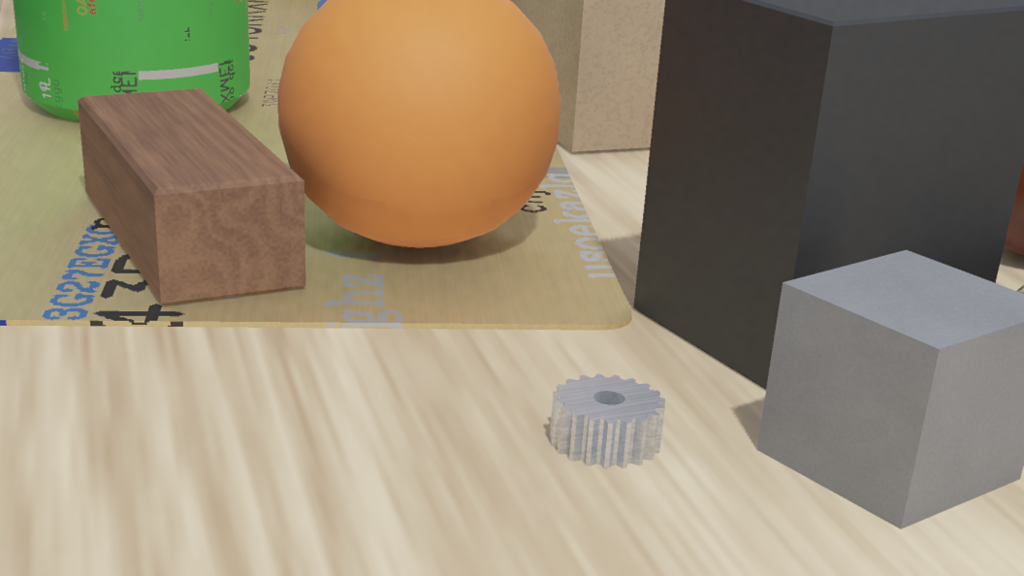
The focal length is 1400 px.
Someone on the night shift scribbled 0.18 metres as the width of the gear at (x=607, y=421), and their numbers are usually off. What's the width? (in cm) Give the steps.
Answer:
Depth ≈ 30.3 cm
Endpoints: (551, 417), (661, 425)
Size in the image = √((661 - 551)² + (425 - 417)²) = 110 px
True size = depth · size in the image / focal length = 30.3 · 110 / 1400 = 2.4 cm
